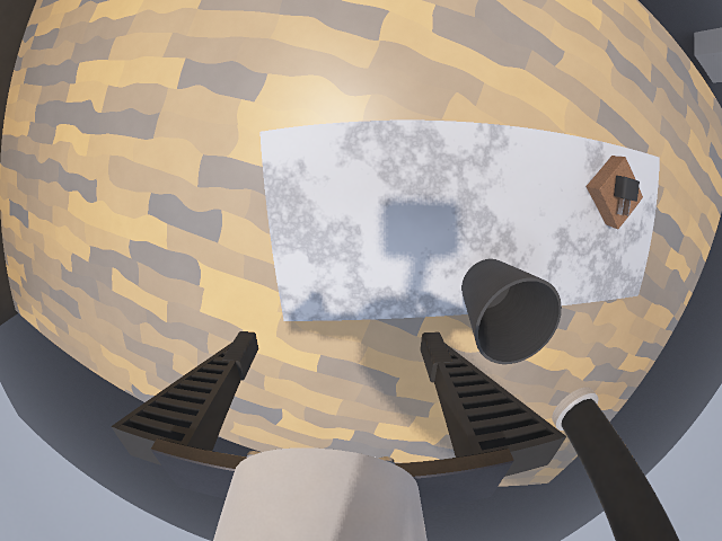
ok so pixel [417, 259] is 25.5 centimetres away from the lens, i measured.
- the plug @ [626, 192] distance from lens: 18.7 centimetres.
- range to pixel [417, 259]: 25.5 centimetres.
